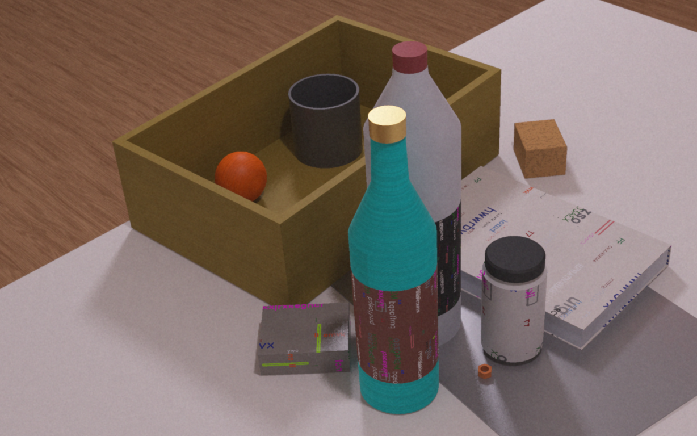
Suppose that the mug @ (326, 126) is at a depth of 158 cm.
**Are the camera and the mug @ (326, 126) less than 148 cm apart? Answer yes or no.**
no

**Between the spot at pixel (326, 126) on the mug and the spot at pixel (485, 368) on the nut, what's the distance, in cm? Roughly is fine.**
about 48 cm

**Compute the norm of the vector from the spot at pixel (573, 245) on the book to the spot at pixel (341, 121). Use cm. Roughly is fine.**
about 40 cm

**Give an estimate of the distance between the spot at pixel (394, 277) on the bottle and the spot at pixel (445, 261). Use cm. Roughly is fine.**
about 15 cm

